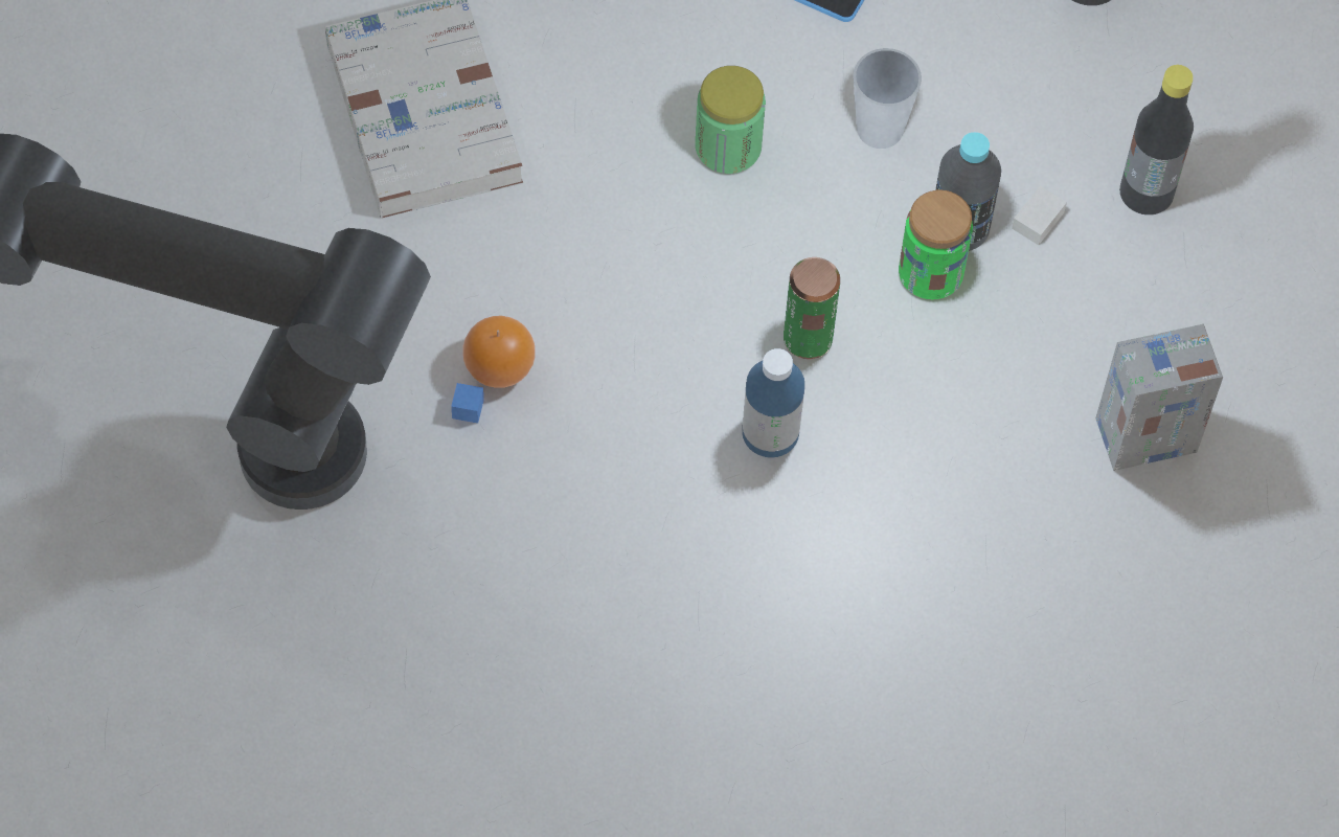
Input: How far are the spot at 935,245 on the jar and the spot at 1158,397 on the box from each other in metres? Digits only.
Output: 0.29
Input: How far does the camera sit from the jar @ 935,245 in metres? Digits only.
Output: 3.63
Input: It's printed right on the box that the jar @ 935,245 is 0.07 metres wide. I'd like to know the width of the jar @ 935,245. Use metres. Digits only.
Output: 0.07
